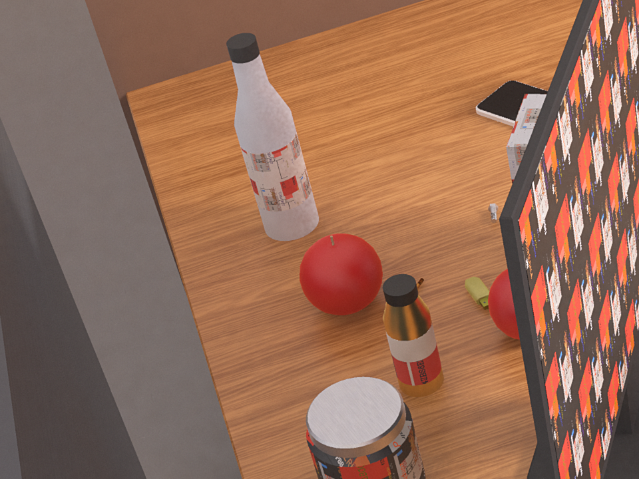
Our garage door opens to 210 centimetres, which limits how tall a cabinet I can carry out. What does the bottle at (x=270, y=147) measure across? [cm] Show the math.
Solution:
Depth ≈ 155.0 cm
Opposite edges: (239, 144), (295, 128)
Apparent span = √((295 − 239)² + (144 − 128)²) = 58 px
Focal length ≈ 1520 px
Actual span = depth × apparent span / focal length = 155.0 × 58 / 1520 = 5.9 cm
